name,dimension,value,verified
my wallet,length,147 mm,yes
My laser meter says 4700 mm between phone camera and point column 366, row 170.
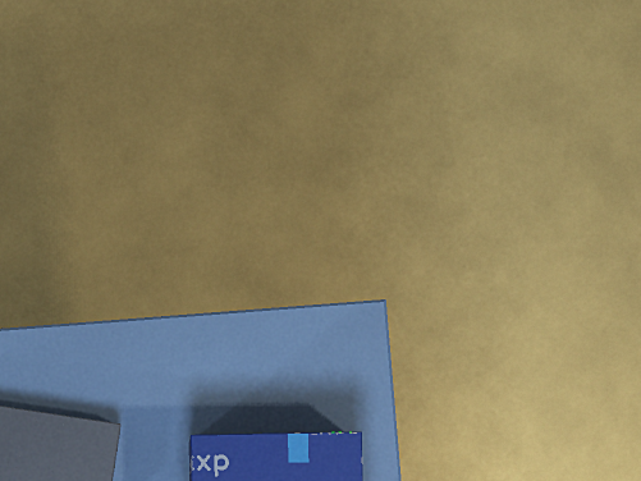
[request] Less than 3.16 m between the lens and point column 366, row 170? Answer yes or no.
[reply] No
